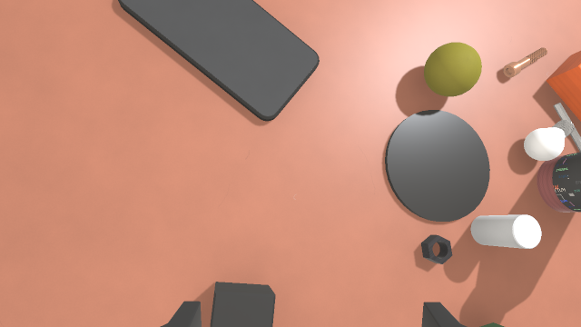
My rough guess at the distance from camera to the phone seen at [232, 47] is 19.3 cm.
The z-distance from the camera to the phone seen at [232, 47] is 26.9 cm.
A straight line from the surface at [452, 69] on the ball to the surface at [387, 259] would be 15.3 cm long.
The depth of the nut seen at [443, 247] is 27.8 cm.
